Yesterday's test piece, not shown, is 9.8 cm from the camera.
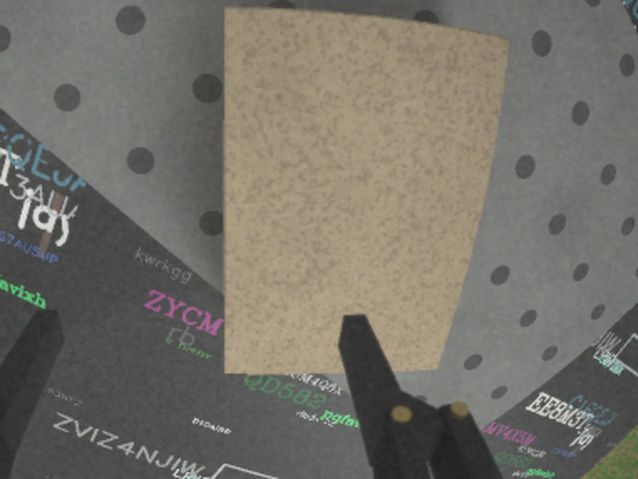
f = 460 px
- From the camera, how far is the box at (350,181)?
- approx. 17 cm
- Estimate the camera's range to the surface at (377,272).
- approx. 19 cm
